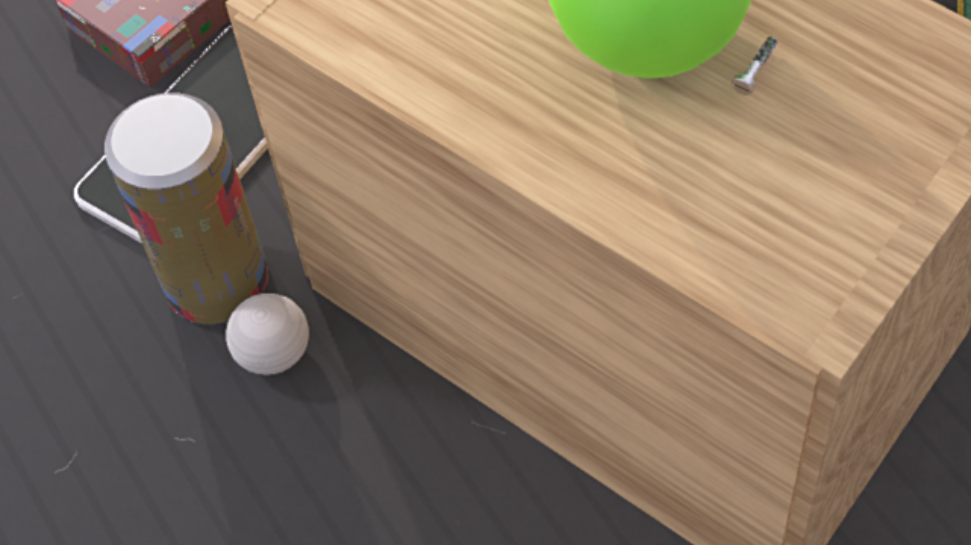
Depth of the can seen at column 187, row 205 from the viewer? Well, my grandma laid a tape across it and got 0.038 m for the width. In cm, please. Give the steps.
Physical size = 3.8 cm (given)
Edges: (137, 231), (241, 186)
Apparent size = √((241 − 137)² + (231 − 186)²) = 113 px
Focal length ≈ 1700 px
Depth = focal length × physical size ÷ apparent size = 1700 × 3.8 ÷ 113 = 57.2 cm
